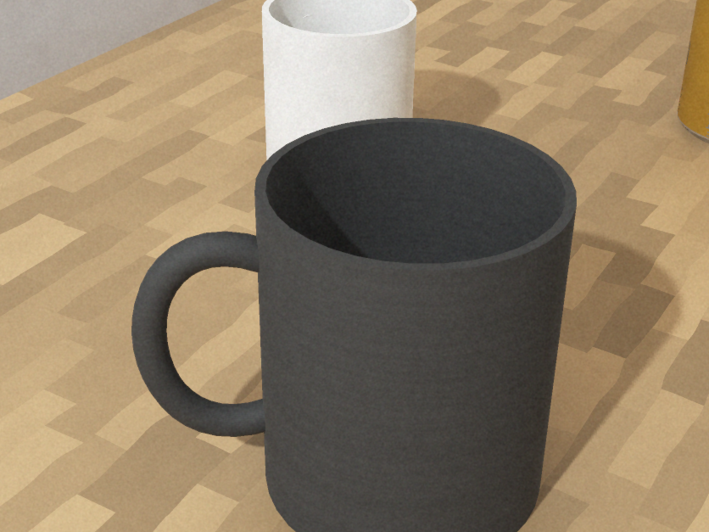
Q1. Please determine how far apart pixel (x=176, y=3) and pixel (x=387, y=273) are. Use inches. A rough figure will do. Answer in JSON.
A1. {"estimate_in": 27}

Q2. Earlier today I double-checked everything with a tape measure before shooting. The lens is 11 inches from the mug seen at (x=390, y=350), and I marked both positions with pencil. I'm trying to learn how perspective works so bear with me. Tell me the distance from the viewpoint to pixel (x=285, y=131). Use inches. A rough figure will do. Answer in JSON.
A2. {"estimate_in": 19}

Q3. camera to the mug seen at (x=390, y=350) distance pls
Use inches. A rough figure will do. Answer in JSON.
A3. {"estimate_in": 11}

